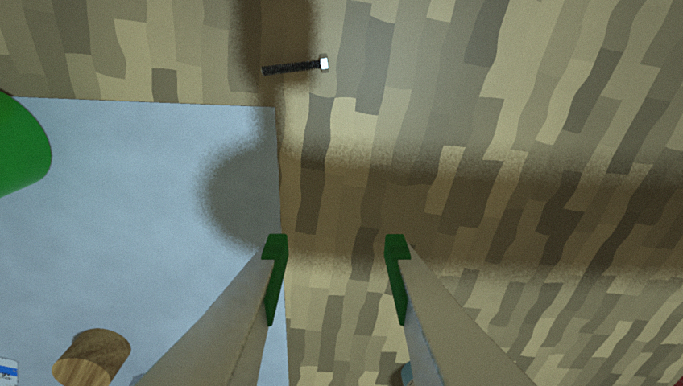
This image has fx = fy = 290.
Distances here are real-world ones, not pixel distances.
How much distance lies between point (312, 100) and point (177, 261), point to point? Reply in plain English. Around 142 millimetres.
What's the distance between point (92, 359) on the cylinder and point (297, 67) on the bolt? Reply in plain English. My estimate is 241 millimetres.
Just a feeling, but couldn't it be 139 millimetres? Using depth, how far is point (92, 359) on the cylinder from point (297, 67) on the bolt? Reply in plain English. It comes to 241 millimetres.
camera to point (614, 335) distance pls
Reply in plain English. I'd estimate 248 millimetres.
